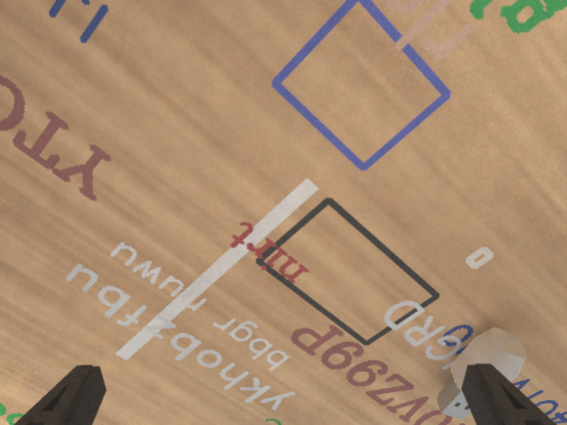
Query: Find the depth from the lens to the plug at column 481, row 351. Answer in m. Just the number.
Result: 0.127
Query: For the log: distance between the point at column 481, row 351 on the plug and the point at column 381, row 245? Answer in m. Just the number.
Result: 0.043
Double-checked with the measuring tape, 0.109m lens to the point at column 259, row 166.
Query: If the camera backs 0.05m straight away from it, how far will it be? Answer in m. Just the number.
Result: 0.159
